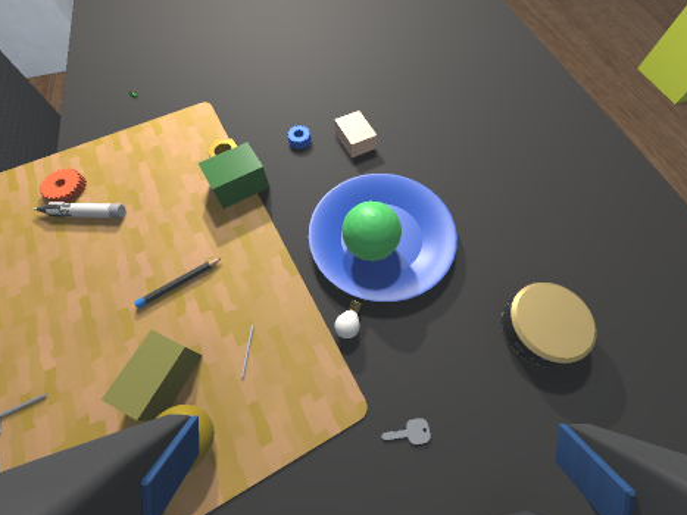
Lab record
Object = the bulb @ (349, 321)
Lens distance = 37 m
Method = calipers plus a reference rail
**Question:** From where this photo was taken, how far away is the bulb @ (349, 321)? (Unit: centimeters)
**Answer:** About 36.8cm, going by the photo. Is 37 m a typo?

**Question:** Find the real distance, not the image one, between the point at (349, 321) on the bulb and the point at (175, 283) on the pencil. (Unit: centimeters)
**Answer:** About 20.7cm.

